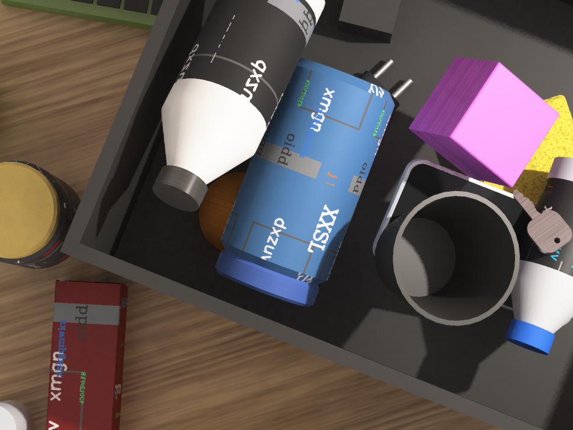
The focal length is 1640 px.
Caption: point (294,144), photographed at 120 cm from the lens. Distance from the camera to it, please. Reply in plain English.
Depth: 120 cm.
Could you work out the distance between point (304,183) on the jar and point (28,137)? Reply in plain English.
I get 28.2 cm.
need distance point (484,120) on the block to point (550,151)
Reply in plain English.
I get 14.4 cm.
